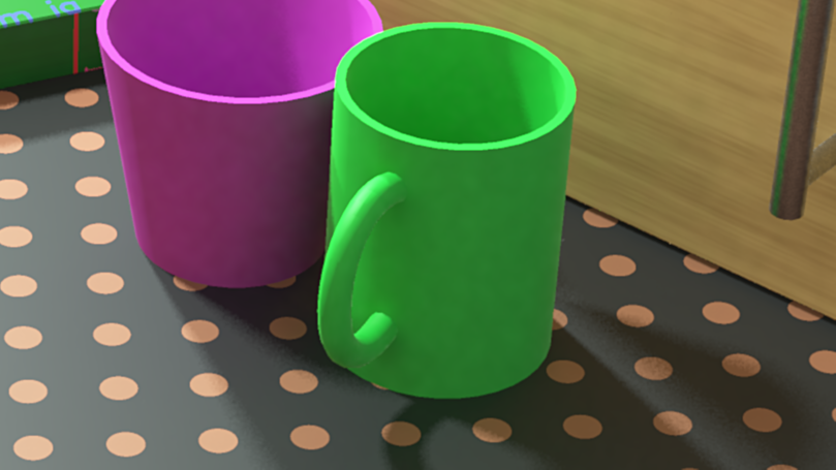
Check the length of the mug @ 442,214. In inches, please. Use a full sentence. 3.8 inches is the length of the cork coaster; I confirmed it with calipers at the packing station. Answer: The longest visible dimension of the mug @ 442,214 is 4.6 inches.
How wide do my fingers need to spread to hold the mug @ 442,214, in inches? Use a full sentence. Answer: Width-wise, the mug @ 442,214 comes in at 2.8 inches.
